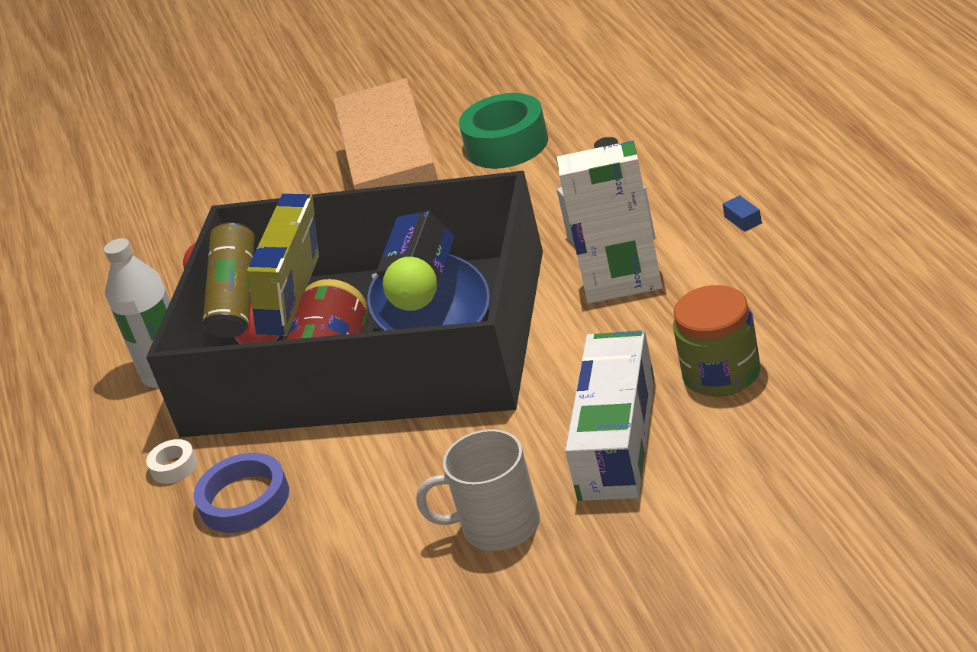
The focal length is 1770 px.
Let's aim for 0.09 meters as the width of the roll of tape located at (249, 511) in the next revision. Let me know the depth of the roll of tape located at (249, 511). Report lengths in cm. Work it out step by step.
True size ≈ 9.9 cm
Edge pixels: (197, 510), (284, 475)
Size in the image = √((284 − 197)² + (510 − 475)²) = 94 px
Depth = focal length × true size / size in the image = 1770 × 9.9 / 94 = 186.4 cm
